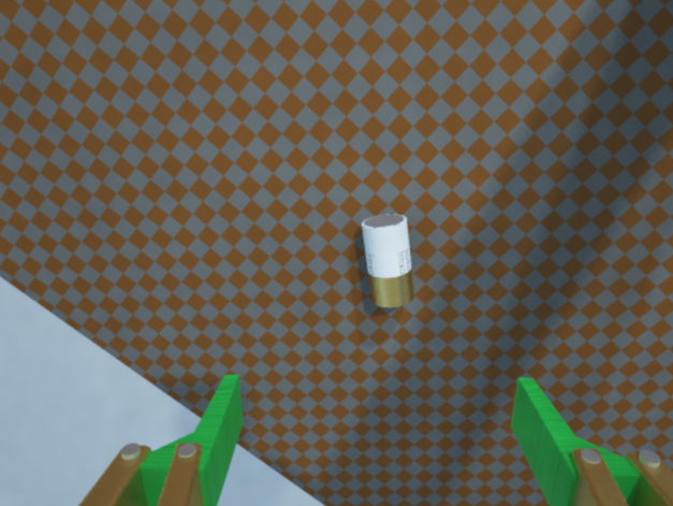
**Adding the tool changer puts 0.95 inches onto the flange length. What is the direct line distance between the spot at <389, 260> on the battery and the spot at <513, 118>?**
4.1 inches

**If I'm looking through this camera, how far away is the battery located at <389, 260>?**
10.5 inches

